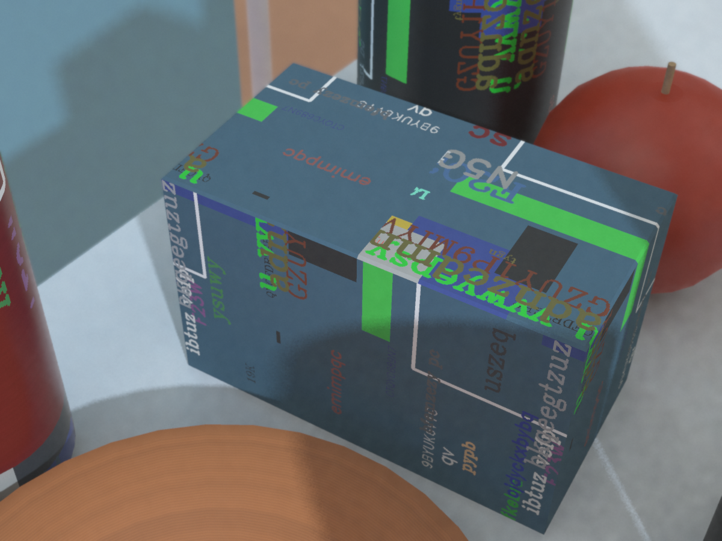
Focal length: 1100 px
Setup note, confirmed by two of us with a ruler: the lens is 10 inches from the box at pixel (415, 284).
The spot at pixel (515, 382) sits 10 inches from the camera.
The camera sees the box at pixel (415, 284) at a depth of 10 inches.
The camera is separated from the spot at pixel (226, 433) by 11 inches.
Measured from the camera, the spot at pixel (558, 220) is 11 inches away.
